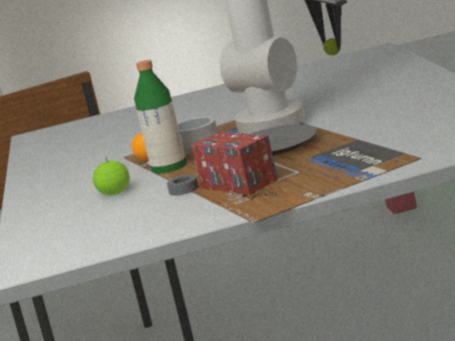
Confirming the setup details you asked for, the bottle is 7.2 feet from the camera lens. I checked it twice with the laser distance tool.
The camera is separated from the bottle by 7.2 feet.
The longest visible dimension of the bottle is 0.8 feet.
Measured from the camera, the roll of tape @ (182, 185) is 6.7 feet away.
